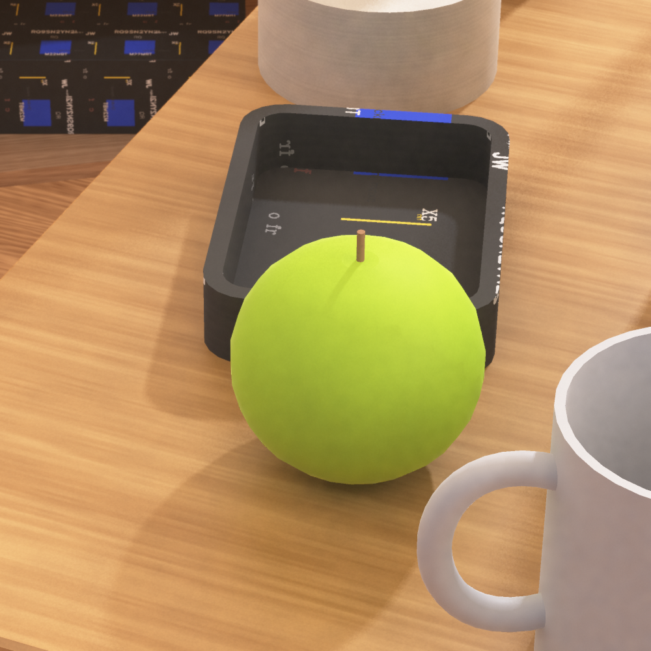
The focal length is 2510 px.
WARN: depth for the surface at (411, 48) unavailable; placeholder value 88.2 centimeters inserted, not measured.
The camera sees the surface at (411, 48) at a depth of 97.2 centimeters.
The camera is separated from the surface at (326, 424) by 75.5 centimeters.
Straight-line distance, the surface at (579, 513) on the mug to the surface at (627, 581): 2.2 centimeters.
